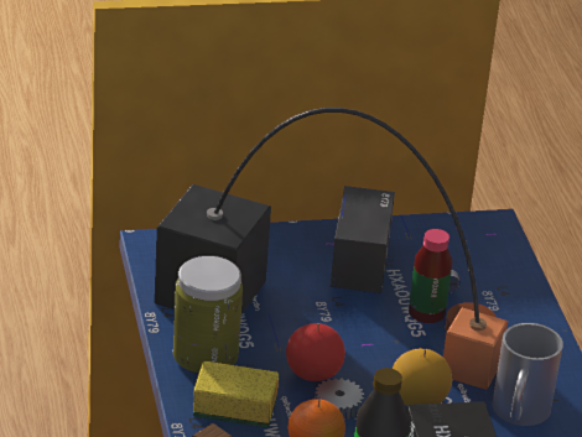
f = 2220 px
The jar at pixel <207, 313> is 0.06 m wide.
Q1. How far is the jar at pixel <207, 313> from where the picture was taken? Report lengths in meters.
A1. about 1.98 m

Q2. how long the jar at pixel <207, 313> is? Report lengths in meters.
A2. about 0.09 m

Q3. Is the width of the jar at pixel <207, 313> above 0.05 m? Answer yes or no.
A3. yes

